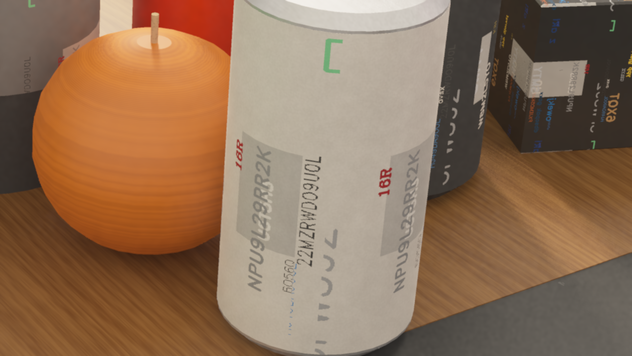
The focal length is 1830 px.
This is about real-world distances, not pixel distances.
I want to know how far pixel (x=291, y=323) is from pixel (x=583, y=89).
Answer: 198 mm
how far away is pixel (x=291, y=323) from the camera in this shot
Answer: 581 mm
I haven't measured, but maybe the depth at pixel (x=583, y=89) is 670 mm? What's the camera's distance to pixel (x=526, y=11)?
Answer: 713 mm
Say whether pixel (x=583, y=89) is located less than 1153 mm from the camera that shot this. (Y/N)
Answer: Y
